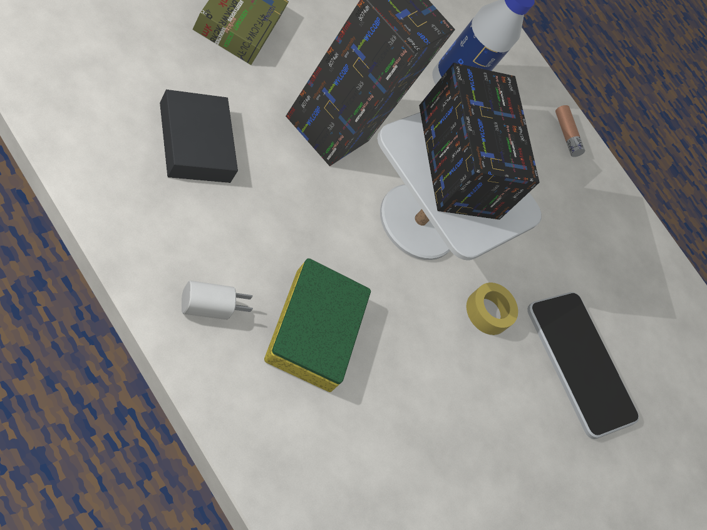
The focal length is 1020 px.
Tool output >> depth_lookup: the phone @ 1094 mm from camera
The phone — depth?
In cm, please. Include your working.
Distance = 109.4 cm (your figure)
No estimate is needed, so the answer is 109.4 cm.
